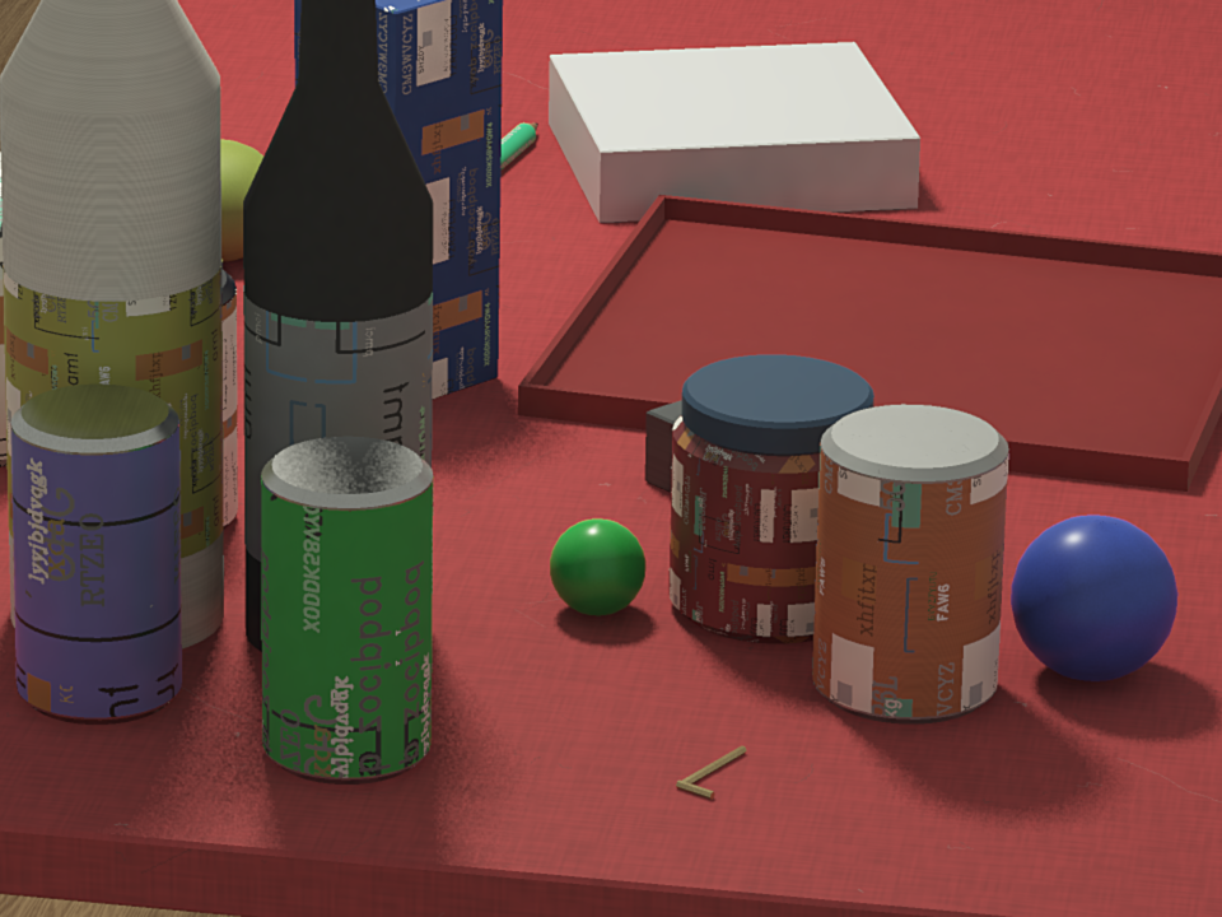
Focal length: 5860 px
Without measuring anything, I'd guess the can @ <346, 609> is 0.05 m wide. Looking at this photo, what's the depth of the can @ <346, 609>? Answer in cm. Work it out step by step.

True size ≈ 6.5 cm
Edges: (262, 610), (432, 610)
Apparent size = 432 − 262 = 170 px
Distance = focal length × true size / apparent size = 5860 × 6.5 / 170 = 224.1 cm
